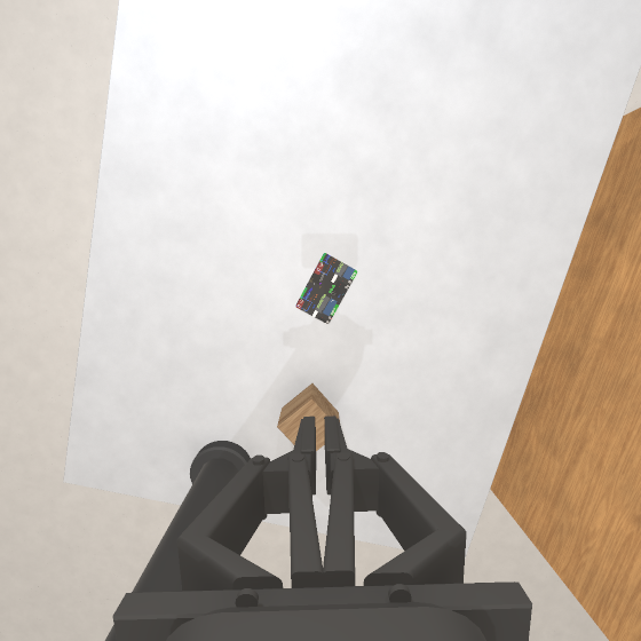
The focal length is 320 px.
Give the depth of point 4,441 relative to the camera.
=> 117.8 cm
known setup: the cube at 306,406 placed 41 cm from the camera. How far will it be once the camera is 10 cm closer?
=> 31 cm
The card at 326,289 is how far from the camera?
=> 44.5 cm
